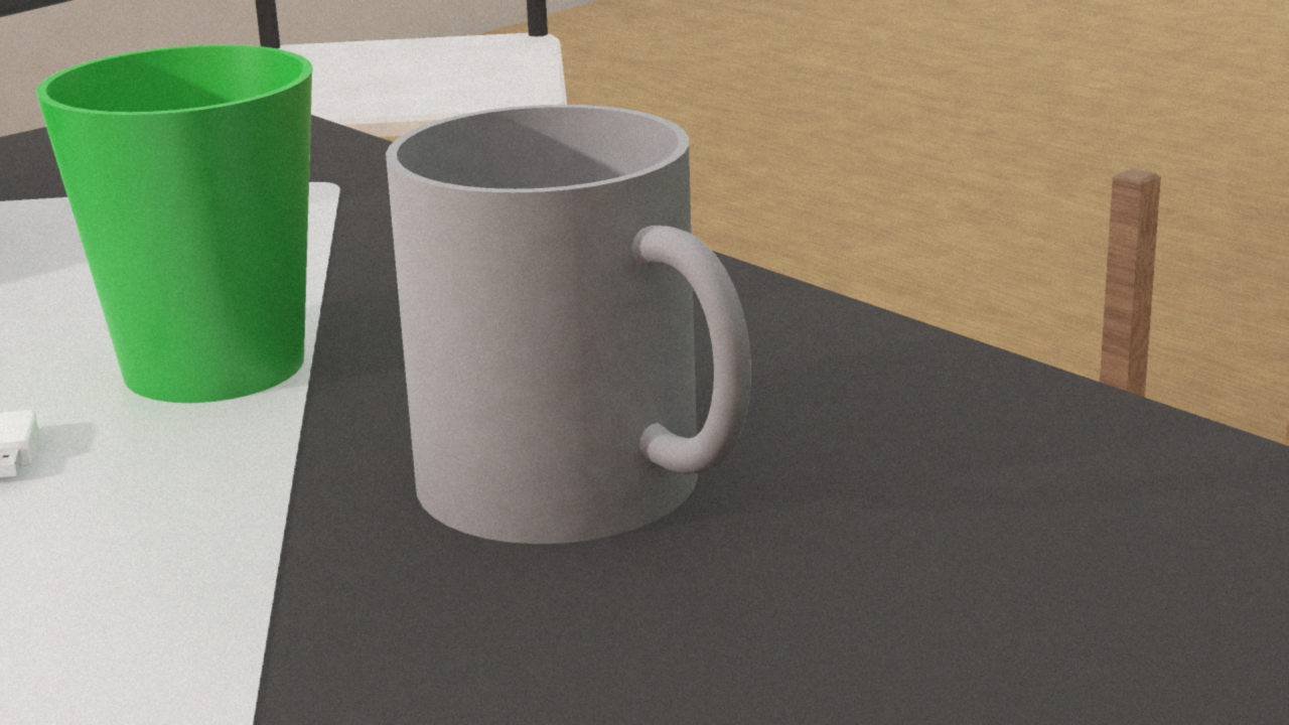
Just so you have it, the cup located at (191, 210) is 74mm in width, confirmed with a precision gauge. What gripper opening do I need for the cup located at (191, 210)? 74mm.
